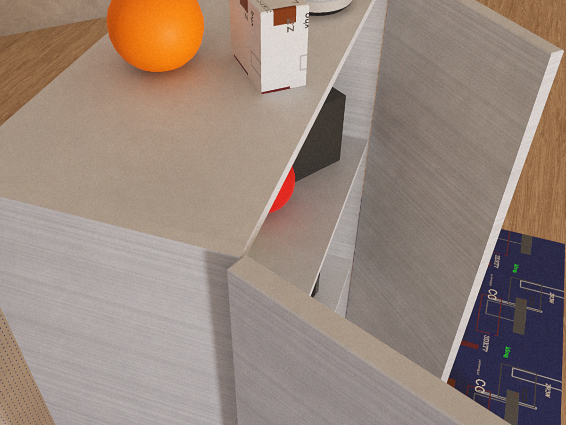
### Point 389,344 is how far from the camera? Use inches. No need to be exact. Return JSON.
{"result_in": 35}

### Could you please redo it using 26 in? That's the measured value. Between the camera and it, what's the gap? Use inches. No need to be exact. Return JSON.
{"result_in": 26}

